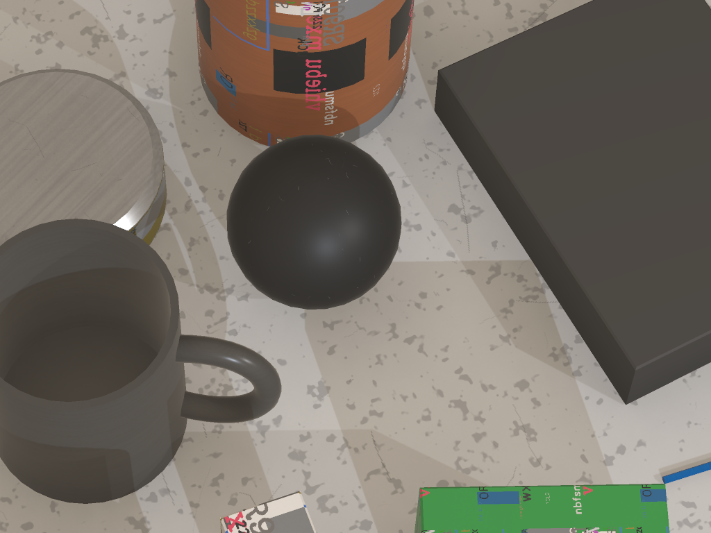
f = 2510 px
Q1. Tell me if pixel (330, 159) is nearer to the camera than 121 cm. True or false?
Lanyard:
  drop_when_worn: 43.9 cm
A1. True

